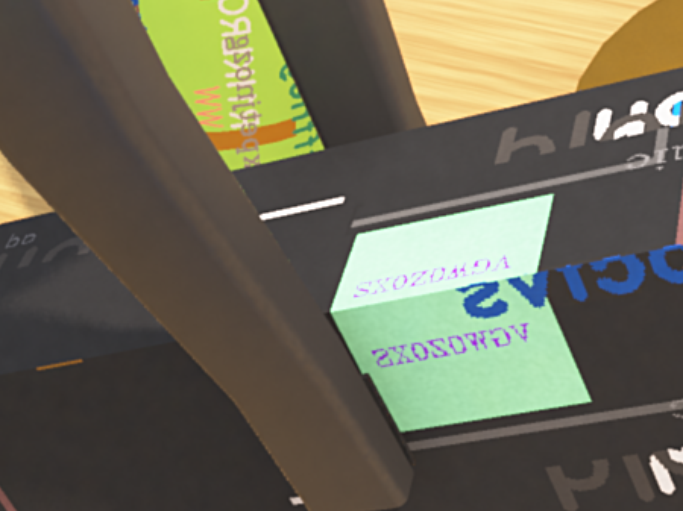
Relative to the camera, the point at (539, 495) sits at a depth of 22.2cm.
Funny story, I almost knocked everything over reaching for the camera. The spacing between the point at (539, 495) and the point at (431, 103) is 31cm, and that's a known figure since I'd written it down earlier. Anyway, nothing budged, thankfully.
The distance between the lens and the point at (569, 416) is 20.5cm.
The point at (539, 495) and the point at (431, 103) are 31cm apart.
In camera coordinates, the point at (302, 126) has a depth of 37.8cm.
